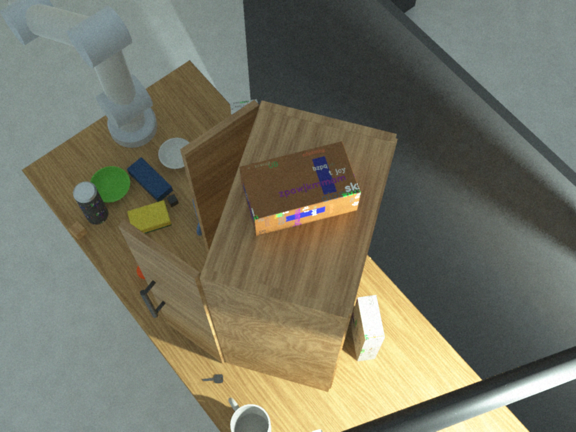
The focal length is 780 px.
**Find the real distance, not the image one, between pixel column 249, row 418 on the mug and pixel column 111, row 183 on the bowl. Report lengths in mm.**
659 millimeters

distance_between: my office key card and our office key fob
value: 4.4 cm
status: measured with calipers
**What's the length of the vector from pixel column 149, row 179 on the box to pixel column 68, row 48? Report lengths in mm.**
1406 millimeters

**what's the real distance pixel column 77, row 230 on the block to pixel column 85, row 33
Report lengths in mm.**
476 millimeters

